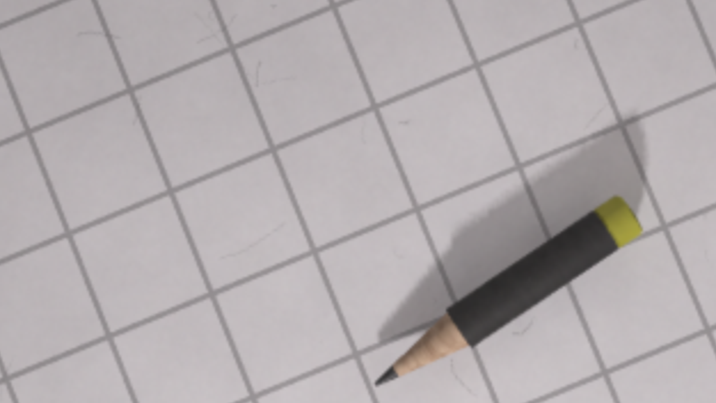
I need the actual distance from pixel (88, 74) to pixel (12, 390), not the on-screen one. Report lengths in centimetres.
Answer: About 11.6 cm.
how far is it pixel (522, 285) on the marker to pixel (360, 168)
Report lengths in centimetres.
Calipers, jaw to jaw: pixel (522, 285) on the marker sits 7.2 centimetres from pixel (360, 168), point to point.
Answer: 7.2 cm
